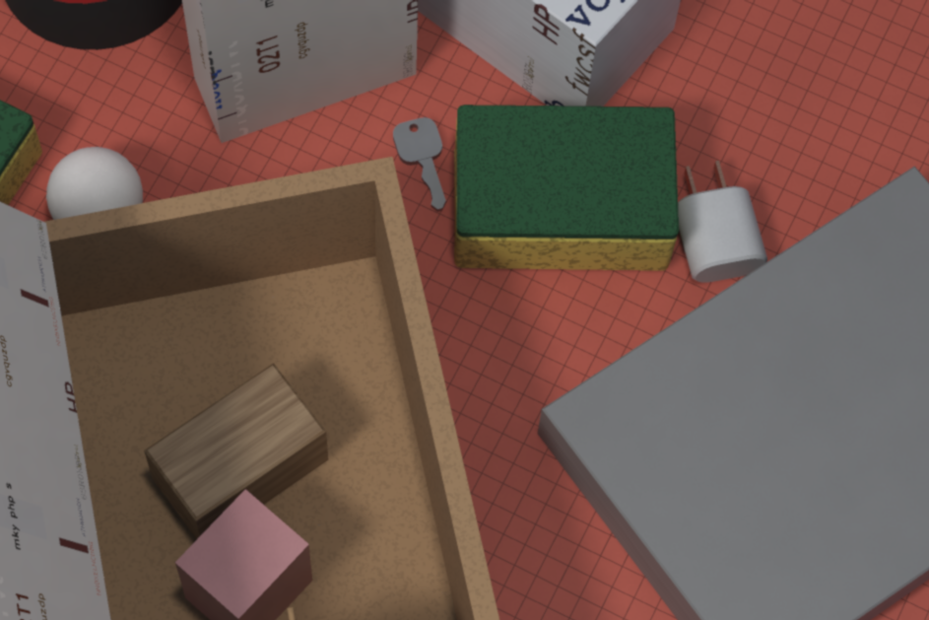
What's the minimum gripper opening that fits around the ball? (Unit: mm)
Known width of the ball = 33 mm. 33 mm
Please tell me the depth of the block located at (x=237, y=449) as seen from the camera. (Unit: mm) about 801 mm
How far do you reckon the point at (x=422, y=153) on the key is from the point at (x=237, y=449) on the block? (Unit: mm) about 149 mm
